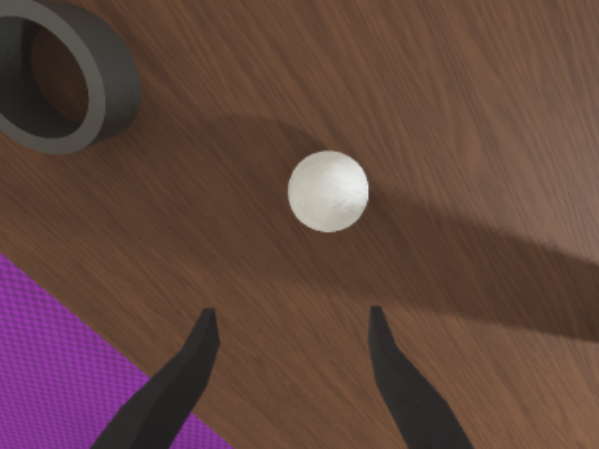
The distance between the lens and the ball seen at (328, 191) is 24.8 centimeters.
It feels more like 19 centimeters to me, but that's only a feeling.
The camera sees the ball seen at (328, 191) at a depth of 24.8 centimeters.
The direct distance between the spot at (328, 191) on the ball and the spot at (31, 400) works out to 200 centimeters.
